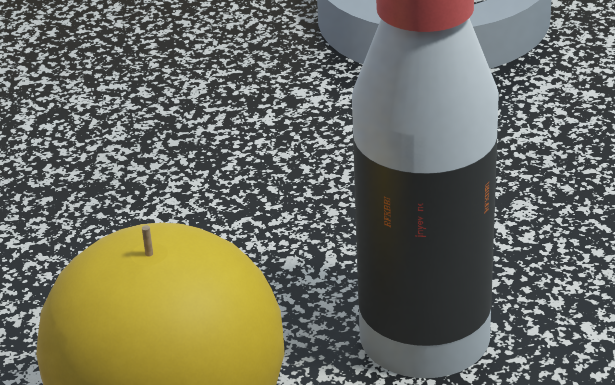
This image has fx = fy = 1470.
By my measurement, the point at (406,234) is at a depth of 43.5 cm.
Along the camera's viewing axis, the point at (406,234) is 43.5 cm out.
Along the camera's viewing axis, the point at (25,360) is 48.2 cm out.
